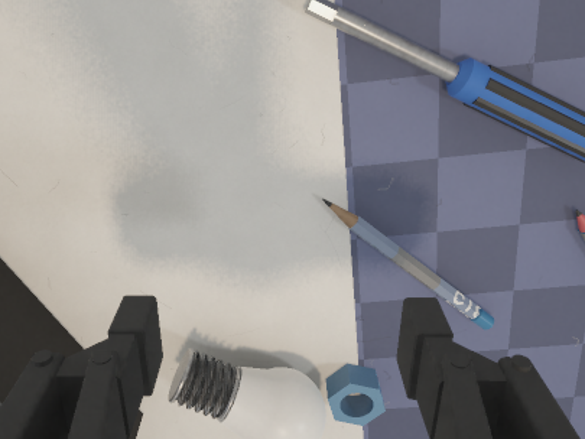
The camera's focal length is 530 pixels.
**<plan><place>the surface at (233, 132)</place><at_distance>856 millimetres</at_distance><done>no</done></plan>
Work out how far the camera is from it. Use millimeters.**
About 211 millimetres

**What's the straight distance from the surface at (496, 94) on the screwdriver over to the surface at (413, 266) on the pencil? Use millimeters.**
About 82 millimetres

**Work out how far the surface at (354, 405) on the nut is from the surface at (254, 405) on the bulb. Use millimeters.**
About 62 millimetres

